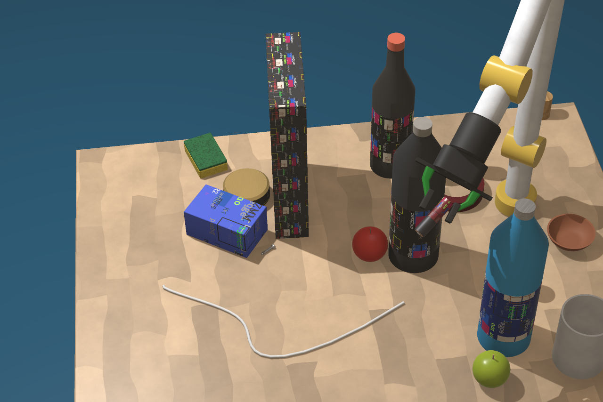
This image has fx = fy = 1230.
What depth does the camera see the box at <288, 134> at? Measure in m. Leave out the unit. 2
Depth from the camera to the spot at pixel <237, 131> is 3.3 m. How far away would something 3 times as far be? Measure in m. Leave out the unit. 9.9
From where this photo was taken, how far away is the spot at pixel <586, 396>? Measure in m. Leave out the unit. 1.96
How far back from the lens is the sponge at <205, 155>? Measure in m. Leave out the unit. 2.32
